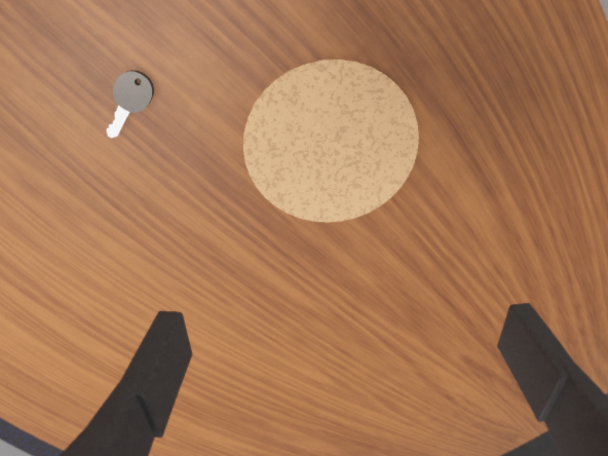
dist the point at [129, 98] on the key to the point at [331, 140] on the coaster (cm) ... 11
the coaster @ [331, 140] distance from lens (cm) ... 19.8
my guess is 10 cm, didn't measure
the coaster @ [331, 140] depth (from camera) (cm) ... 19.8
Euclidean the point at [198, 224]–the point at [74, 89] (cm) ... 11.1
